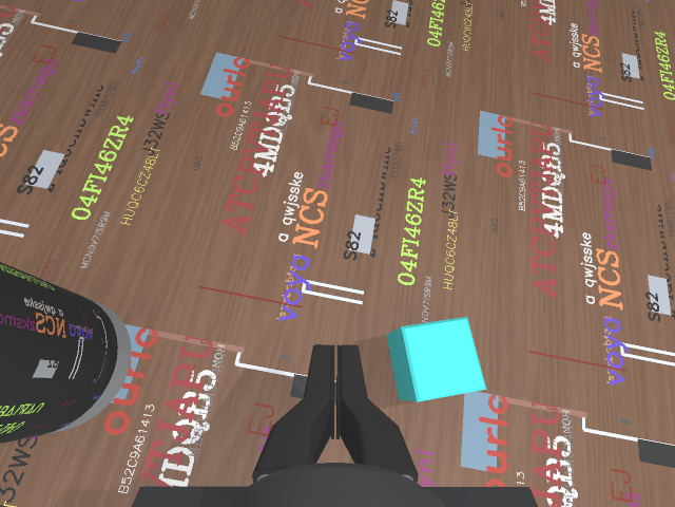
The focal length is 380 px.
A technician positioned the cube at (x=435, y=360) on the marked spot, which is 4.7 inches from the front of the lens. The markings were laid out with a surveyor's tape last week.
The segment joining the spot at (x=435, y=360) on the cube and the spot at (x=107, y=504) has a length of 4.4 inches.
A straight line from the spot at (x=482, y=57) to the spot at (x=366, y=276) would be 5.4 inches long.
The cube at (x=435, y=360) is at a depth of 4.7 inches.
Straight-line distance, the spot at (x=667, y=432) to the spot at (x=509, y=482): 2.6 inches.
